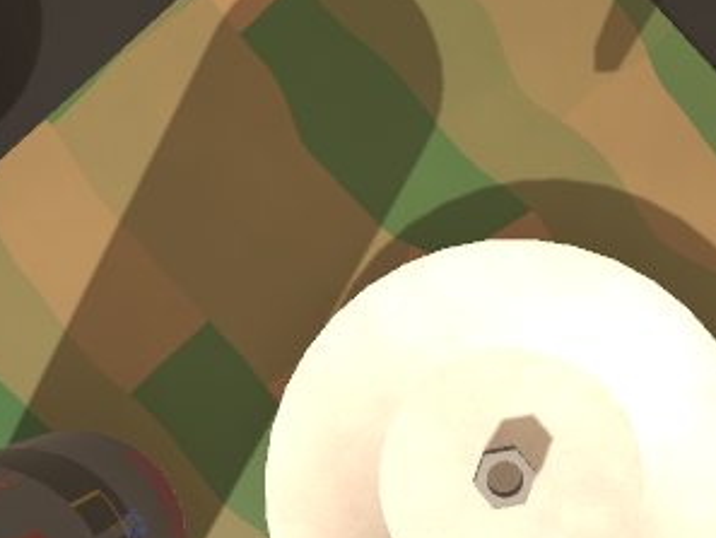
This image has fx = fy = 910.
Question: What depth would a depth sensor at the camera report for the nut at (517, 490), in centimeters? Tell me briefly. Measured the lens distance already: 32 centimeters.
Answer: That's 32 centimeters.

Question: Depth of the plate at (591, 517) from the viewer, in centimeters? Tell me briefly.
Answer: 32.4 centimeters.

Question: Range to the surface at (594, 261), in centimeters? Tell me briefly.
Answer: 31.1 centimeters.

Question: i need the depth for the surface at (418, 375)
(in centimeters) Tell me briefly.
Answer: Depth: 33.1 centimeters.

